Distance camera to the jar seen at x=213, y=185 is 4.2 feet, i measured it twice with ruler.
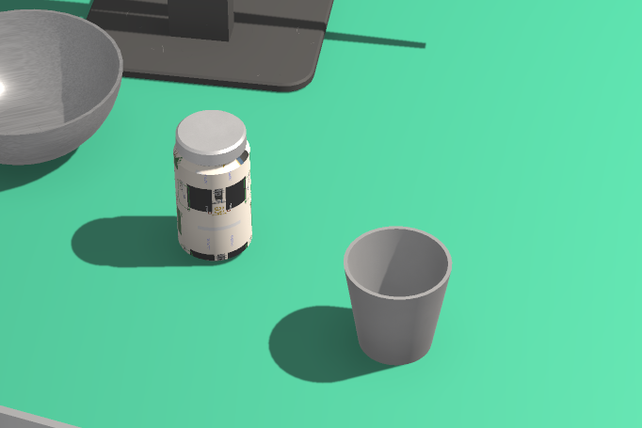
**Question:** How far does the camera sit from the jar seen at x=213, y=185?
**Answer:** 4.2 feet.

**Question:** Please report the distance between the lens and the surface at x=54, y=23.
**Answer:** 4.7 feet.

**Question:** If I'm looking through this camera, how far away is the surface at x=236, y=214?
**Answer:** 4.3 feet.

